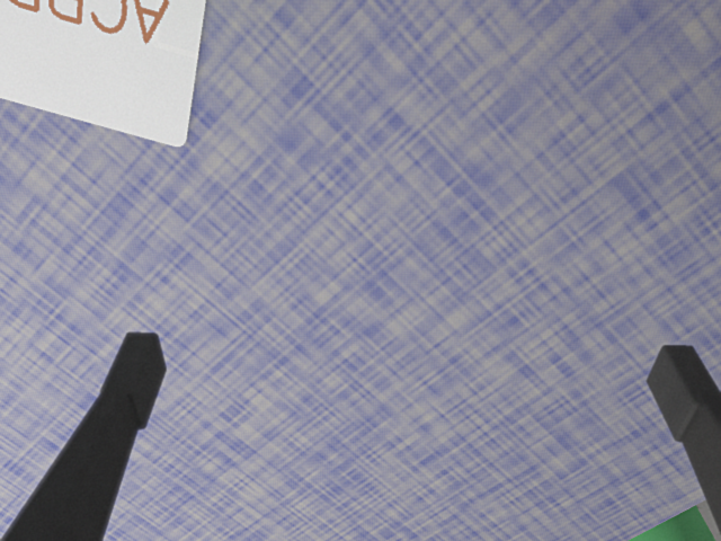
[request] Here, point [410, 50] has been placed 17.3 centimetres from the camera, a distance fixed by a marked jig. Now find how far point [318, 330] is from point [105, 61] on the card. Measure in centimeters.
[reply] Going straight from point [105, 61] on the card to point [318, 330] covers 11.1 centimetres.
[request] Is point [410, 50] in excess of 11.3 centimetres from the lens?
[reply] Yes.
